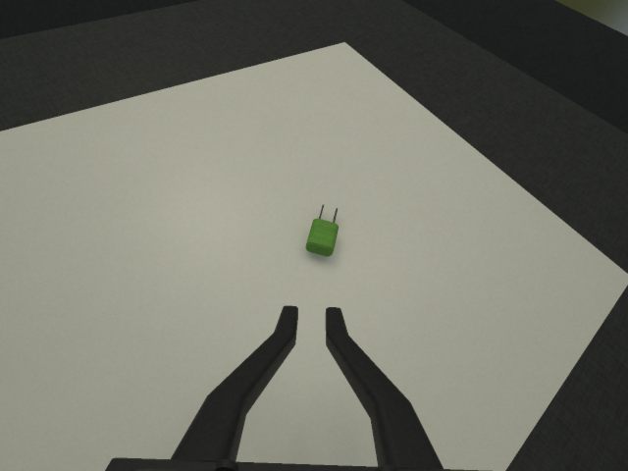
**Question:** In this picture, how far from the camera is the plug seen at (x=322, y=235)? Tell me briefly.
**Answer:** 216 millimeters or so.

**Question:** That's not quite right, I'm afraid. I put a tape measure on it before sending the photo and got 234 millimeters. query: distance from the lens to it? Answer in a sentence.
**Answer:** It's 234 millimeters.

